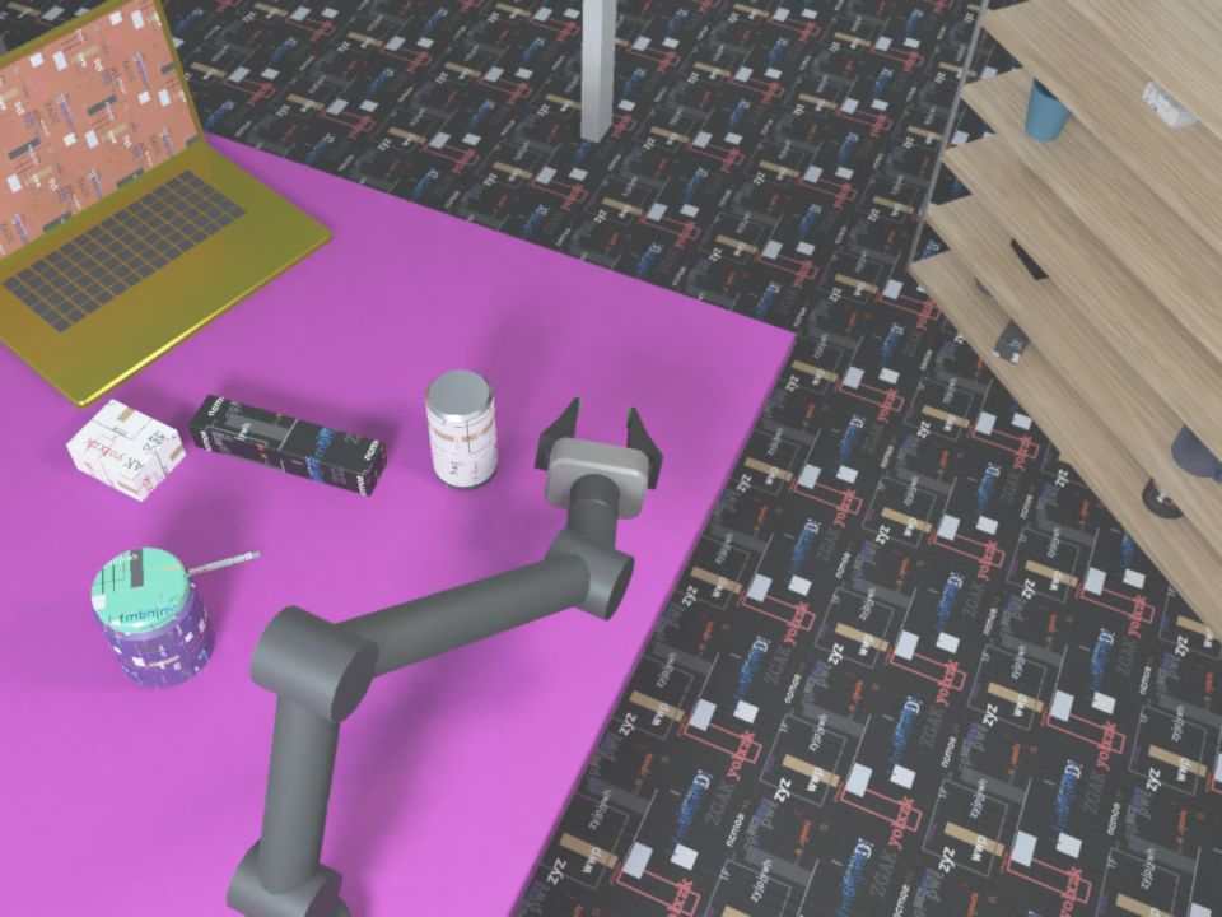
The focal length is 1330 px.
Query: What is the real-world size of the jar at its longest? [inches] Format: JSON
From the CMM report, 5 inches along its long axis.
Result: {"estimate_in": 5}
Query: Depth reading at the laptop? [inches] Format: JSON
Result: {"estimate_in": 61}
